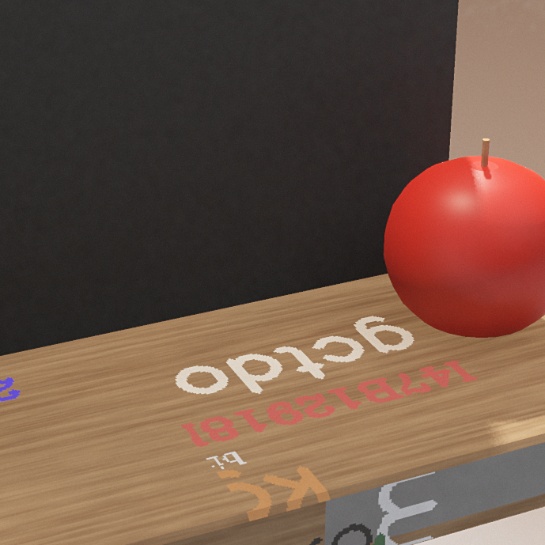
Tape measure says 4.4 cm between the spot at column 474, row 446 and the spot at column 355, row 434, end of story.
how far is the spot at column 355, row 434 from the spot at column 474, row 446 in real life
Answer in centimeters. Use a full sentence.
Going straight from the spot at column 474, row 446 to the spot at column 355, row 434 covers 4.4 cm.
